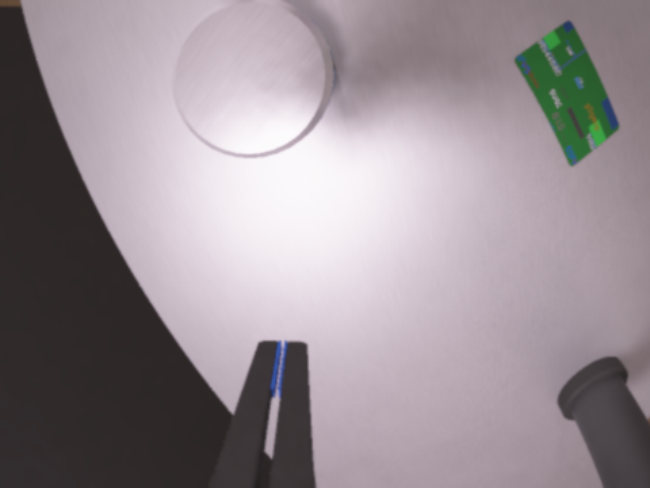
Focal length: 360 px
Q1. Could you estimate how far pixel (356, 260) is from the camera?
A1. Looks like 10 inches.

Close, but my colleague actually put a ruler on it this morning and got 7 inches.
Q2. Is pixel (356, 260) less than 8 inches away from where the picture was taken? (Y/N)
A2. Y

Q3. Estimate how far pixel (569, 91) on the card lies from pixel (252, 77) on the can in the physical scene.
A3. I get 6 inches.

